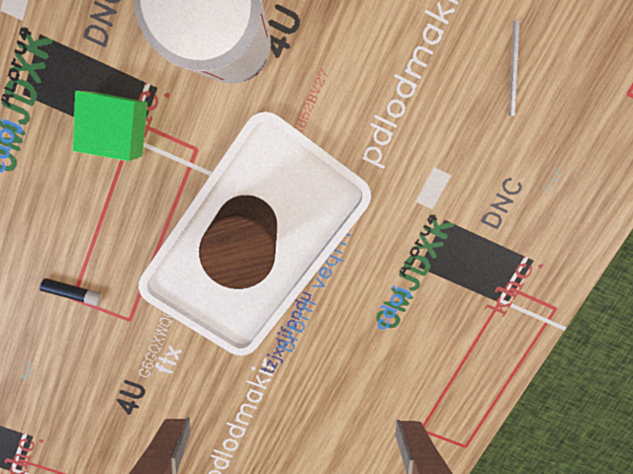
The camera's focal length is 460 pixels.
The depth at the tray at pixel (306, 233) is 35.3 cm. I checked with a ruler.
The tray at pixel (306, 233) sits 35.3 cm from the camera.
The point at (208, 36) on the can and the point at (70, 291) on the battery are 24.7 cm apart.
